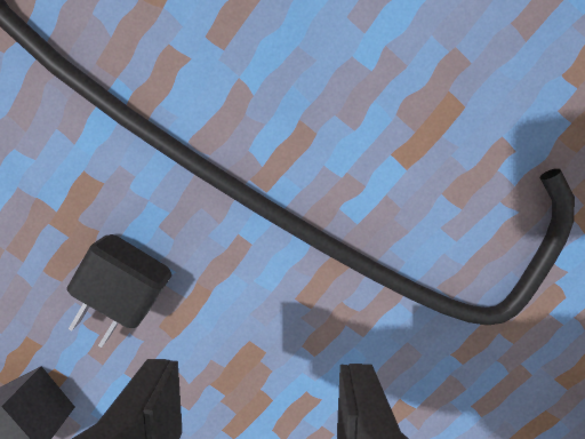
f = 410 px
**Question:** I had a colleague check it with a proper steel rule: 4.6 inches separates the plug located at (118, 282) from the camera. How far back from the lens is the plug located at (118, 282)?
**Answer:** 4.6 inches

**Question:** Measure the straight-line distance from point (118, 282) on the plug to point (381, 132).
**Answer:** 3.4 inches

